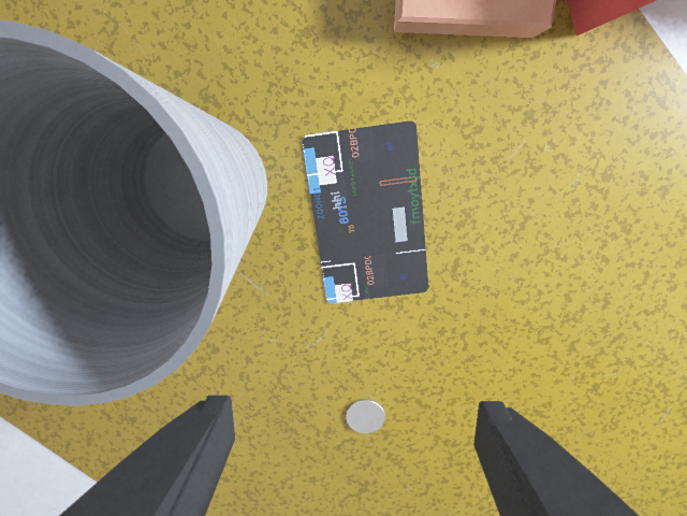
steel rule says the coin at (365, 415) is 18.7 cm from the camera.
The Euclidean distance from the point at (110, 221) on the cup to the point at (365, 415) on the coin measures 13.5 cm.
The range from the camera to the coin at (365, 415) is 18.7 cm.
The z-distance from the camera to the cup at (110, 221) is 13.5 cm.
